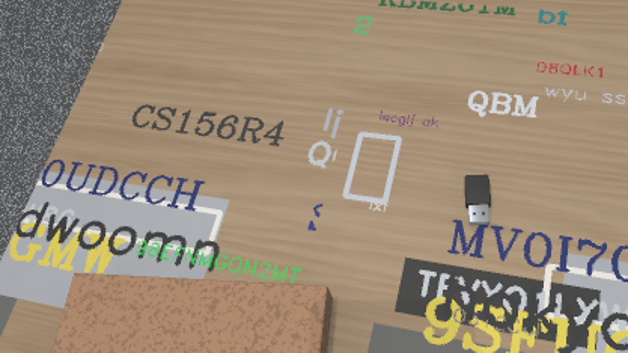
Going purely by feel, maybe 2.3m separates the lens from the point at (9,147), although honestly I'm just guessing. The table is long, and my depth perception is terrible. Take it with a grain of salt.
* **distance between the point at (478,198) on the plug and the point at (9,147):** 1.31m.
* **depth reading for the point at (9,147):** 1.49m.
